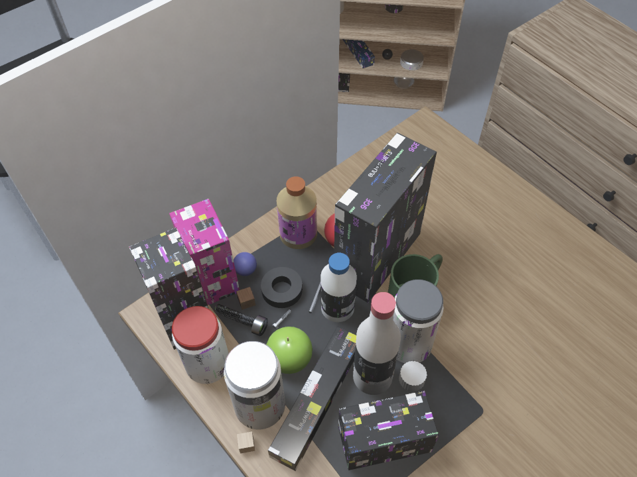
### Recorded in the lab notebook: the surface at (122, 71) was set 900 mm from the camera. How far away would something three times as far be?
2700 mm

